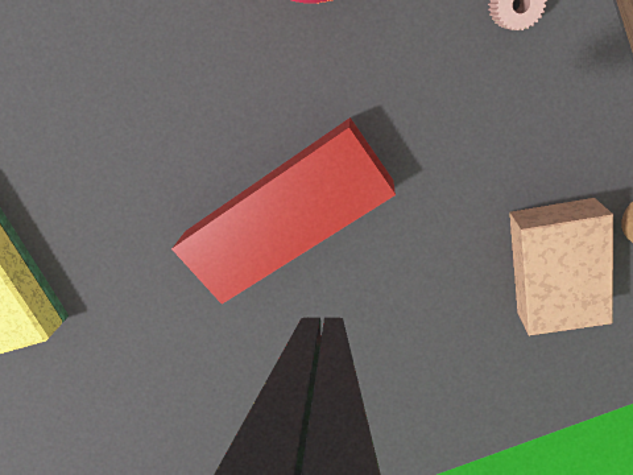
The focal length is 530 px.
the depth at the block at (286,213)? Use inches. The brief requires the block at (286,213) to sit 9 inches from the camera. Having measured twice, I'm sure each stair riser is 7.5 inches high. The block at (286,213) sits 10.5 inches from the camera.
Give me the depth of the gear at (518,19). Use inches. The camera sees the gear at (518,19) at a depth of 8.9 inches.
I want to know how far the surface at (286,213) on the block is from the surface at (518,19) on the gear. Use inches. Measured in 3D, the distance from the surface at (286,213) on the block to the surface at (518,19) on the gear is 5.4 inches.
